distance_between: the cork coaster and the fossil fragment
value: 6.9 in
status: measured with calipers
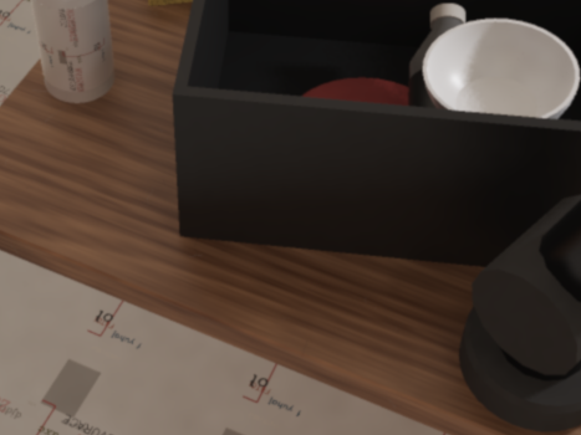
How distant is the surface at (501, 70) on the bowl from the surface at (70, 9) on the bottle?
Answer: around 14.3 in
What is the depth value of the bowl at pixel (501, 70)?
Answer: around 37.4 in
